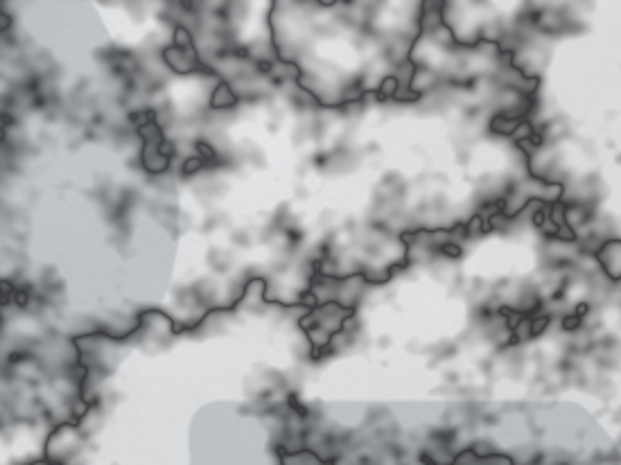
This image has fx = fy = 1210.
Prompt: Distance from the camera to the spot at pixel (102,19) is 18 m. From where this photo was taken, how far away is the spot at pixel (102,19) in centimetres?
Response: About 17.9 cm, going by the photo. Is 18 m a typo?

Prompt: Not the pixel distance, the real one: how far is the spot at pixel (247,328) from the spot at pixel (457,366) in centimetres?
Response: roughly 3.5 cm

